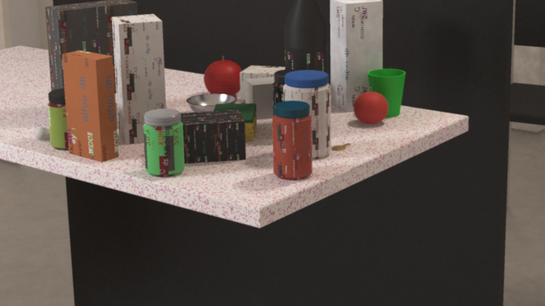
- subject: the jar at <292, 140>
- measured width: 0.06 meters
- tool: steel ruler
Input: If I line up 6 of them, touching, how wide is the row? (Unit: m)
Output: That would be 0.36 meters.
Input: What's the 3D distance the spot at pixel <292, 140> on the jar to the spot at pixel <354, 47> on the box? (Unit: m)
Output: 0.45 meters
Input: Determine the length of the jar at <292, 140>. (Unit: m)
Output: It's 0.12 meters long.
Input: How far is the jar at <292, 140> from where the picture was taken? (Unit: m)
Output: The depth is 1.67 meters.
